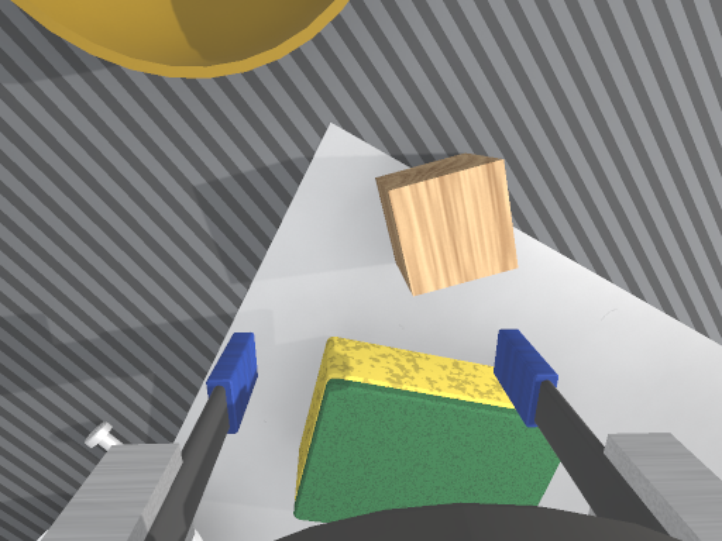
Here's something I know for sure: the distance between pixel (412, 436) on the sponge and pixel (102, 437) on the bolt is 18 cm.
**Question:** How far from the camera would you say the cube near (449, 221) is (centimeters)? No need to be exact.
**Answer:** 17

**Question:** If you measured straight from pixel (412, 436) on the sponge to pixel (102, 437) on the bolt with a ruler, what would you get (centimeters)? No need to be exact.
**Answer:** 18

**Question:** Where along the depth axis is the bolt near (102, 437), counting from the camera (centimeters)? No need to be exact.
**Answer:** 23

